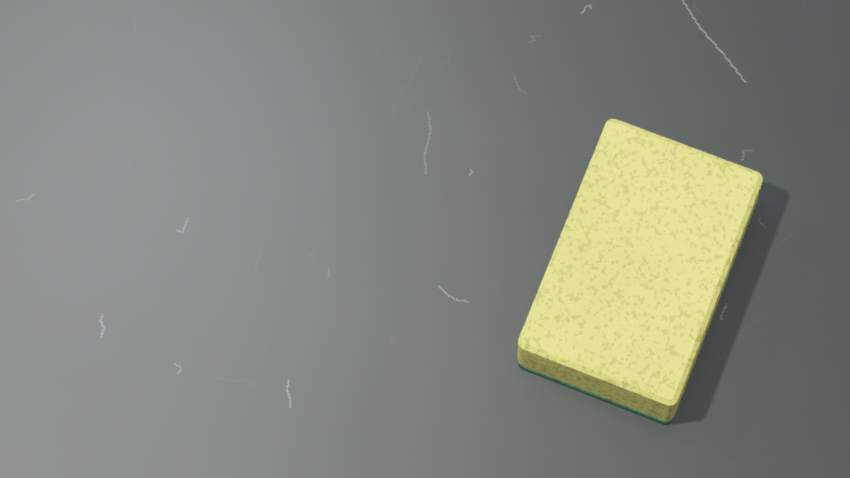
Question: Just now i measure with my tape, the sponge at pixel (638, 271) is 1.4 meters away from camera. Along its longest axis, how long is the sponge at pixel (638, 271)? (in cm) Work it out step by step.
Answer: Depth = 140.0 cm (from the question)
Edges: (589, 395), (686, 146)
Apparent size = √((686 − 589)² + (395 − 146)²) = 267 px
Focal length ≈ 3160 px
Real size = depth × apparent size / focal length = 140.0 × 267 / 3160 = 11.8 cm
